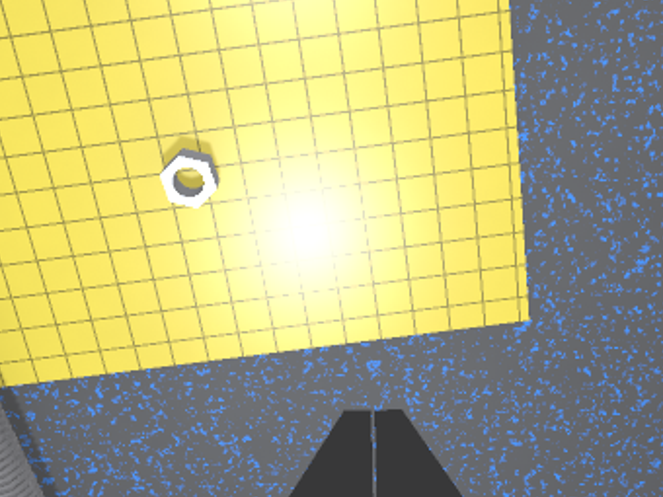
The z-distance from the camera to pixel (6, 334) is 0.376 m.
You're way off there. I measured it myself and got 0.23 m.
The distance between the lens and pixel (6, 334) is 0.23 m.
